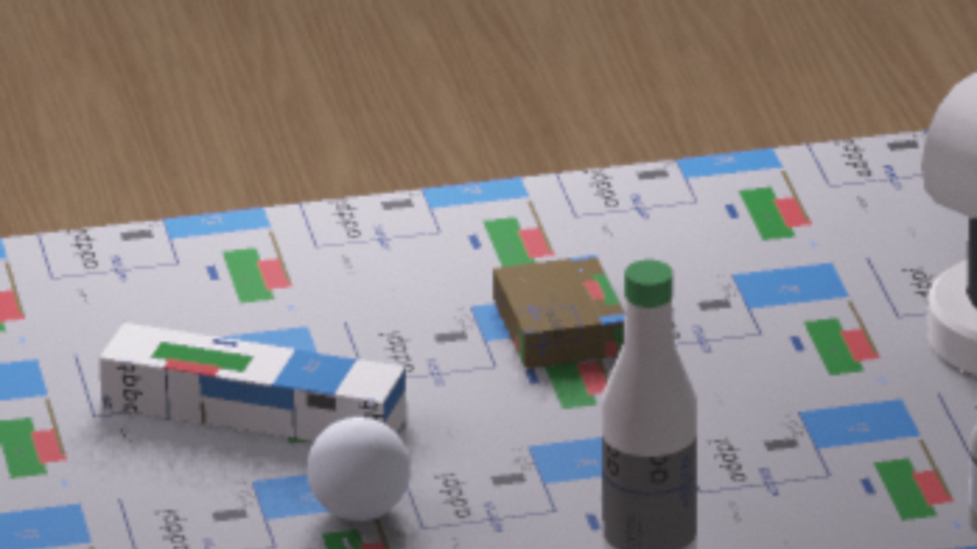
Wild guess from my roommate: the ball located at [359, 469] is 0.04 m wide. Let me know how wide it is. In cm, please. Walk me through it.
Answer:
Distance ≈ 390.3 cm
Opposite edges: (309, 469), (410, 469)
Size in pixels = 410 - 309 = 101 px
Focal length ≈ 6070 px
Actual size = distance * size in pixels / focal length = 390.3 * 101 / 6070 = 6.5 cm
